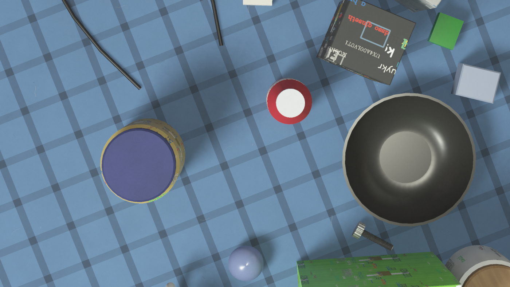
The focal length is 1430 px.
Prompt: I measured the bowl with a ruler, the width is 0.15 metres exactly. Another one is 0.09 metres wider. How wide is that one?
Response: 0.24 metres

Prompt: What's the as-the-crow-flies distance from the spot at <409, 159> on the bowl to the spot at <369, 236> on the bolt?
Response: ~0.1 metres

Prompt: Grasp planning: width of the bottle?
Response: ~0.05 metres

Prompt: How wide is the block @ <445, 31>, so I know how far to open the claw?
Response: ~0.03 metres

